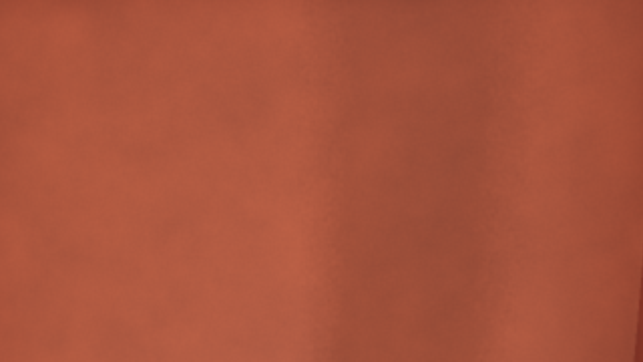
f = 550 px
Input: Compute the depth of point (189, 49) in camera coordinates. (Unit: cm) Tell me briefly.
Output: Estimated at 21.4cm.
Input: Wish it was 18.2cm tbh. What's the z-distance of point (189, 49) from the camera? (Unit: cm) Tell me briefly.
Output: Its depth is about 21.4cm.
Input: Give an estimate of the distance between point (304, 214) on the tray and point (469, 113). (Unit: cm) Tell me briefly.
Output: It comes to 7.1cm.
